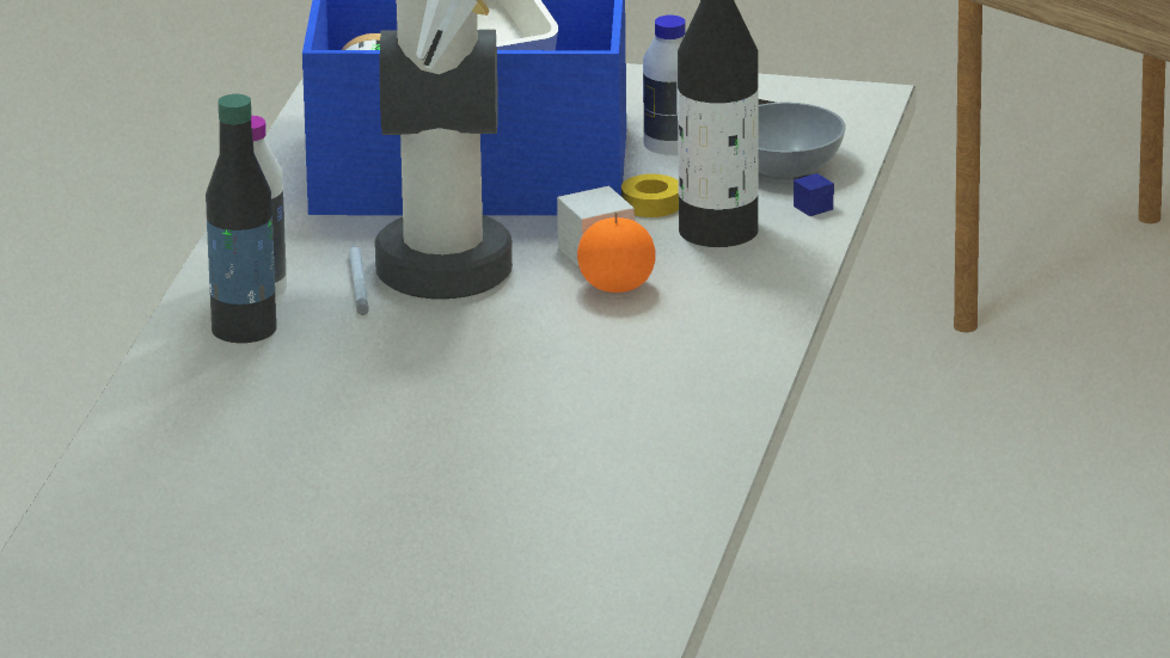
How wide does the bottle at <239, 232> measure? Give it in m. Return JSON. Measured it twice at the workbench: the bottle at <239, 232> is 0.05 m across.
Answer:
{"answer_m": 0.05}
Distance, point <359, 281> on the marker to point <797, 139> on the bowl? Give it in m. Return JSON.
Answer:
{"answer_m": 0.44}
